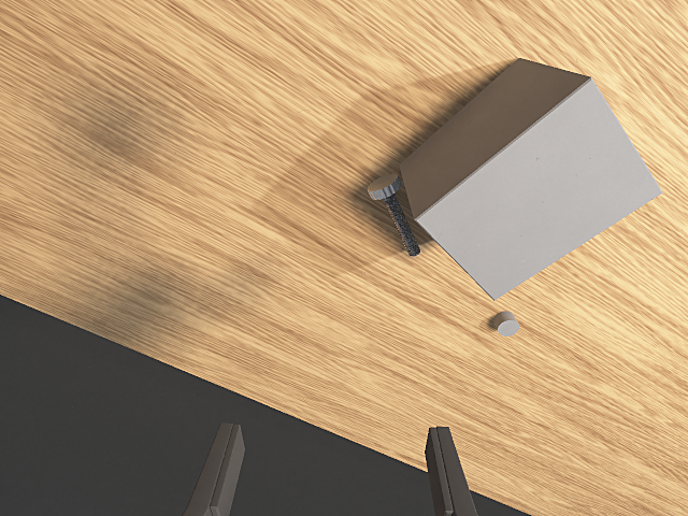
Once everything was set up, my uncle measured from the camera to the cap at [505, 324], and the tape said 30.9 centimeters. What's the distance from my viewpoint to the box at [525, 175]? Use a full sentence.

The depth of the box at [525, 175] is 17.4 centimeters.

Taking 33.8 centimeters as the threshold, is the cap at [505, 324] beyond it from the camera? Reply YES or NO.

NO.

